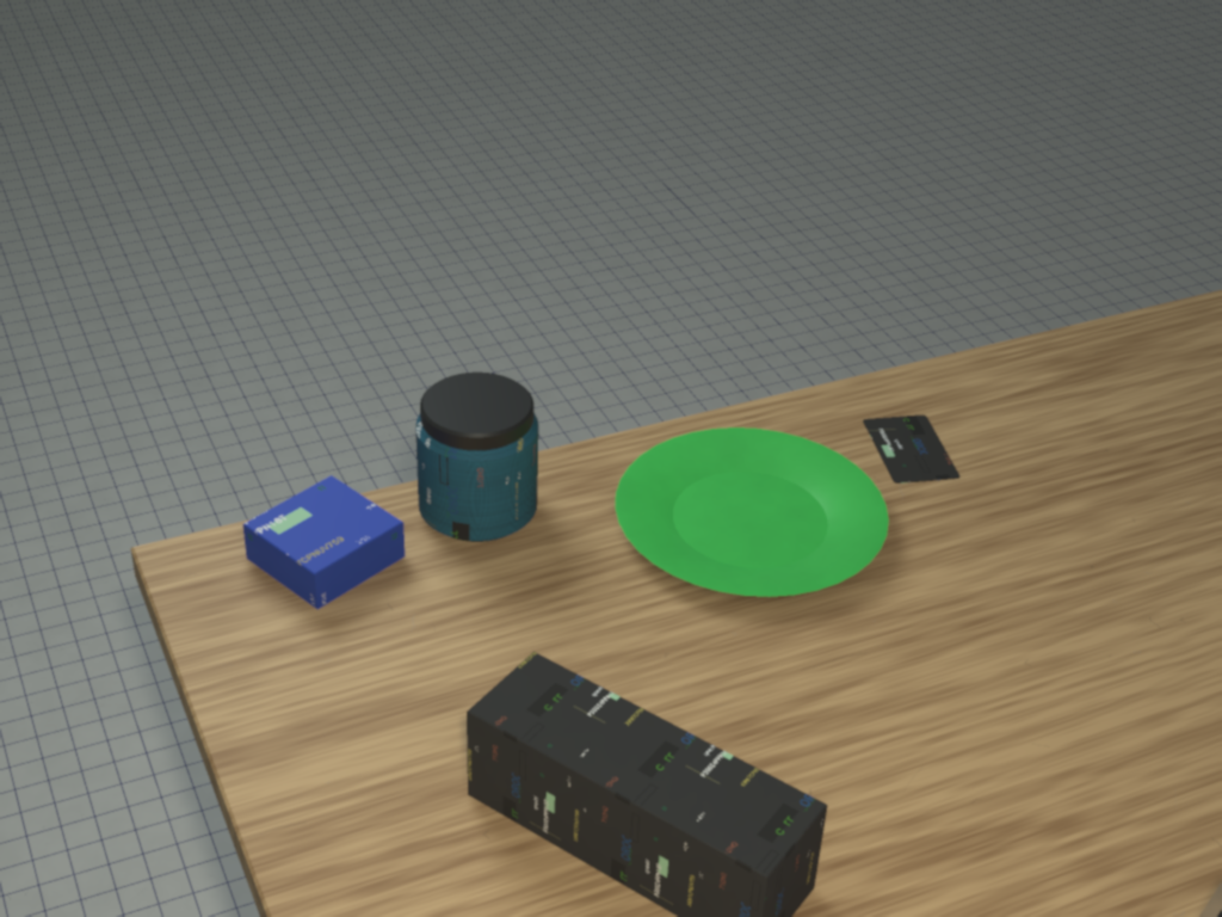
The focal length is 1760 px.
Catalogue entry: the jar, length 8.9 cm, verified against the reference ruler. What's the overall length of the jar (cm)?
8.9 cm

